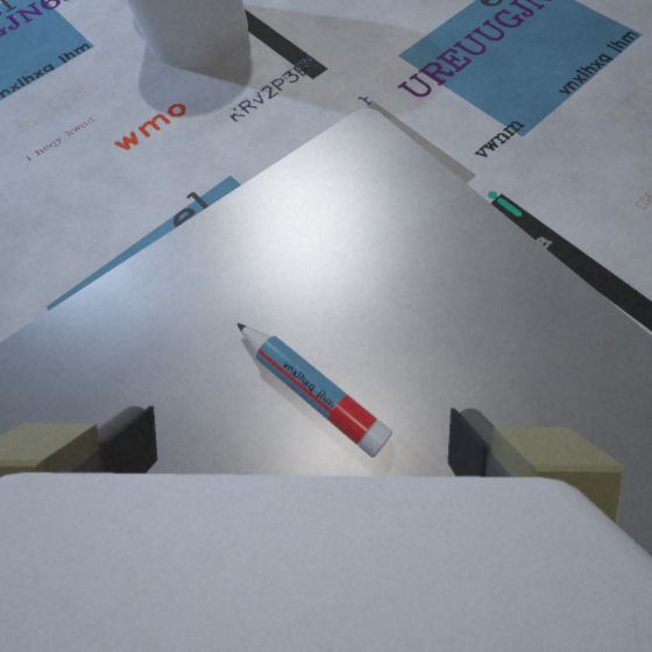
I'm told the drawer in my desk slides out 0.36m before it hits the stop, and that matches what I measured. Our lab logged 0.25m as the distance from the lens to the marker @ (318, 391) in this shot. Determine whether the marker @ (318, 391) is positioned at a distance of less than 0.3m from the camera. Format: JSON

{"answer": true}

